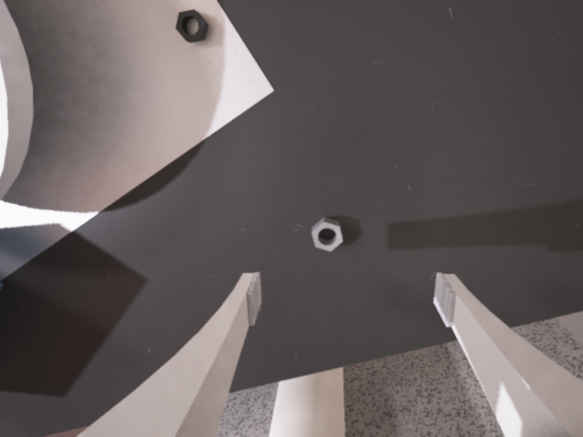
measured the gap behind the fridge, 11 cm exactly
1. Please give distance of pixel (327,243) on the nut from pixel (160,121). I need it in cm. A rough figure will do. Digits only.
11
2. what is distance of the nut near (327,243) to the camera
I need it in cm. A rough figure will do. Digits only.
22
